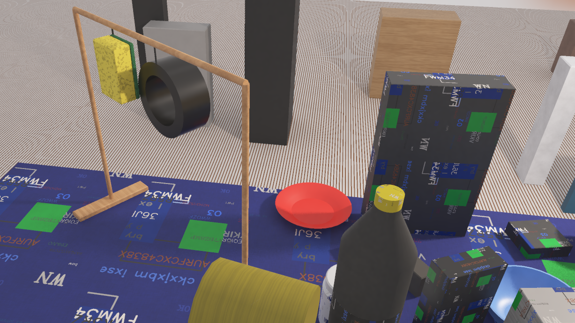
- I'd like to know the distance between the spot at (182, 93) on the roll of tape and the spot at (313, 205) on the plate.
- about 441 mm
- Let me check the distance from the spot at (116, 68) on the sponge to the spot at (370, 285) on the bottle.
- about 455 mm
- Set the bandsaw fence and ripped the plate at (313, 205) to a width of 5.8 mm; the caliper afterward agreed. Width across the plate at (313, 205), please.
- It looks closer to 152 mm, so I'd double-check that 5.8 mm.
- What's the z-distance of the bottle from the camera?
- about 544 mm
